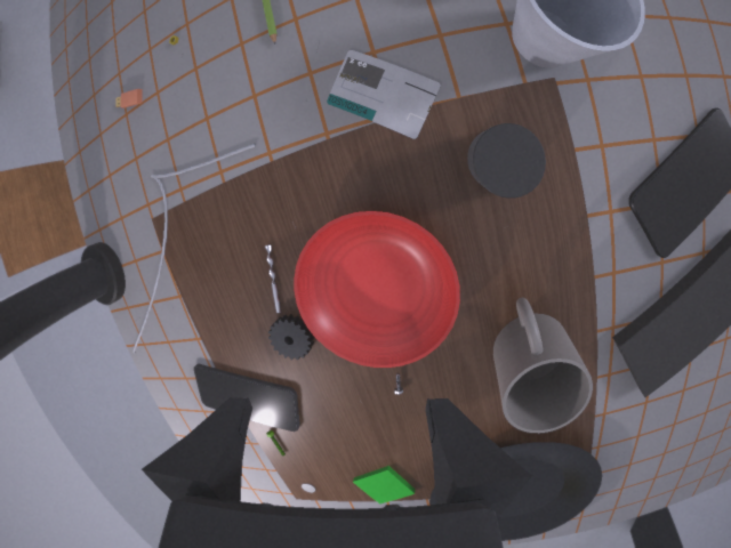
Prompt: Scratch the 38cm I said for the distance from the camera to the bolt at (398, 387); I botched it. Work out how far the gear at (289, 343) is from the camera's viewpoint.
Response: Approximately 36.5cm

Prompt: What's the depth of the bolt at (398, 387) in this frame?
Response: Approximately 36cm

